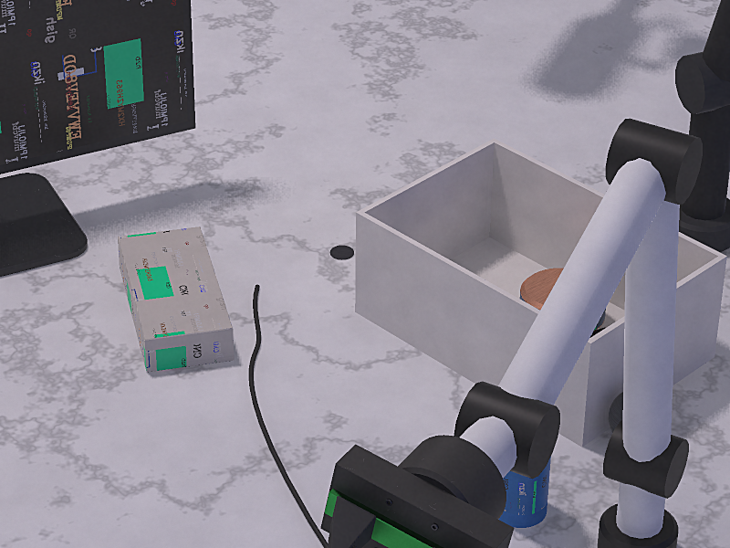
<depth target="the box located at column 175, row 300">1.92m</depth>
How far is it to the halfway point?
Going by the figure you gave, it's 0.96m.
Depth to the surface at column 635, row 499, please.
It's 1.66m away.
